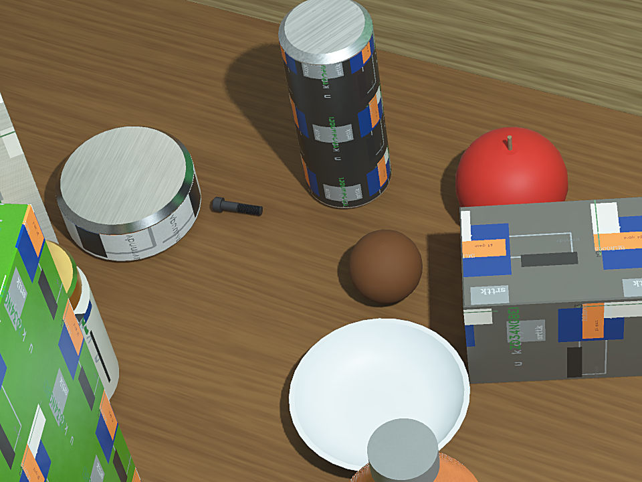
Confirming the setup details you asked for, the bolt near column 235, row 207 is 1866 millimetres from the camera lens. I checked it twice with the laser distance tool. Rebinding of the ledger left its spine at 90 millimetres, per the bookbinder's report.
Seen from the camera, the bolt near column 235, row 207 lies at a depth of 1866 millimetres.
